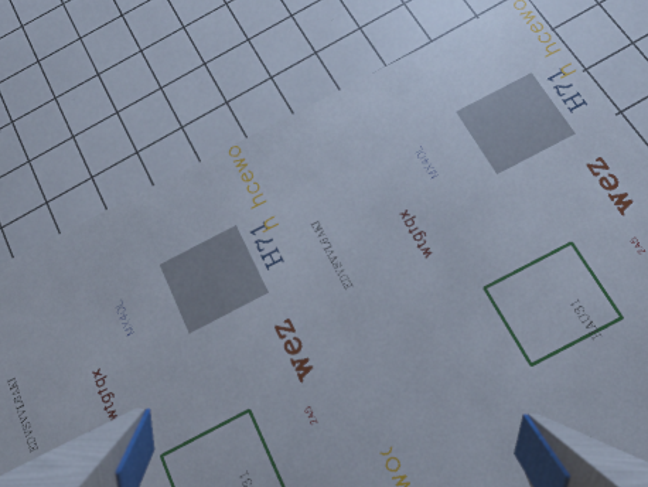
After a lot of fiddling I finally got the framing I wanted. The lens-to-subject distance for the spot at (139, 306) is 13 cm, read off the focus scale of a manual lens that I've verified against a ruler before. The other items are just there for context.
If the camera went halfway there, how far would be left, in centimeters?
That would be 6.5 cm.
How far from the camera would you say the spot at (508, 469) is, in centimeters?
Along the camera's viewing axis, the spot at (508, 469) is 11.4 cm out.
